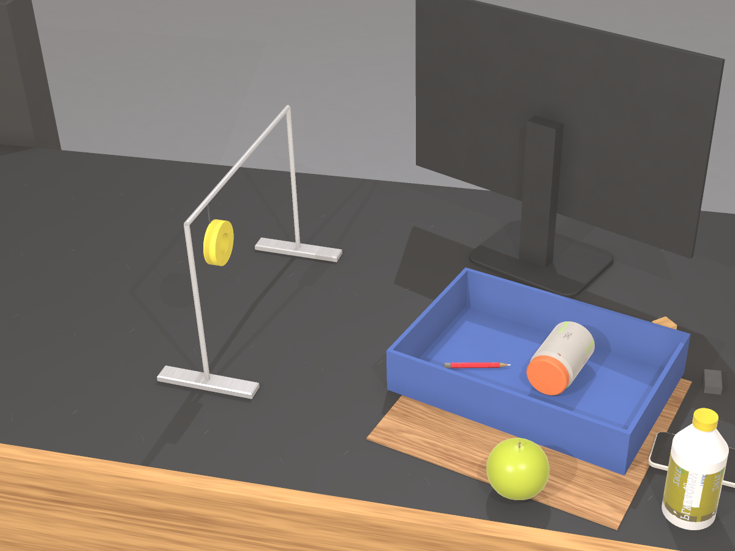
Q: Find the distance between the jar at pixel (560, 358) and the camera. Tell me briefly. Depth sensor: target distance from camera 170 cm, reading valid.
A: Using the given value, 170 cm.
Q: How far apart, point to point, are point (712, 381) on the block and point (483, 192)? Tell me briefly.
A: It comes to 70.5 cm.
